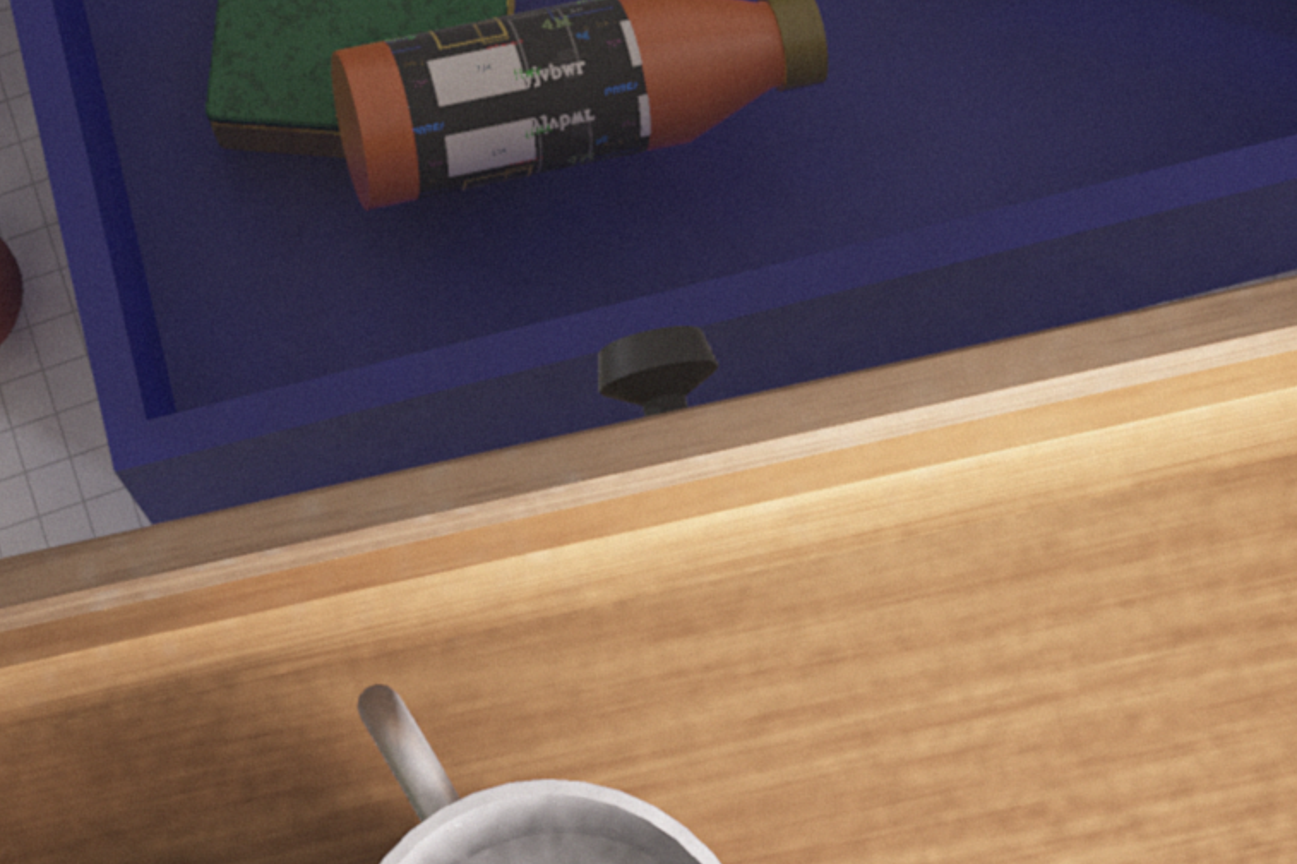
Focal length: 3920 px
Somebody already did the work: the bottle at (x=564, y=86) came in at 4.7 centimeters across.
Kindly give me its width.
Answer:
4.7 centimeters
